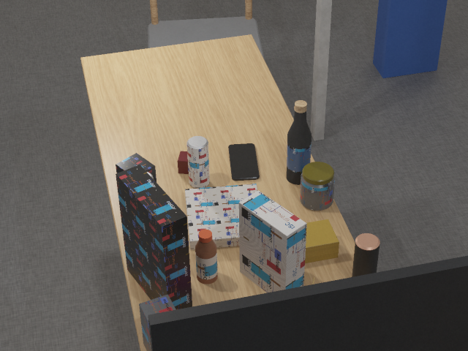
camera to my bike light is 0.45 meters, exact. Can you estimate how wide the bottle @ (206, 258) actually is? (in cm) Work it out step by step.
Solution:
Depth ~ 203.8 cm
Edges: (196, 257), (216, 256)
Apparent size = sqrt((216 - 196)**2 + (257 - 256)**2) = 20 px
Focal length ~ 920 px
Real size = depth * apparent size / focal length = 203.8 * 20 / 920 = 4.4 cm
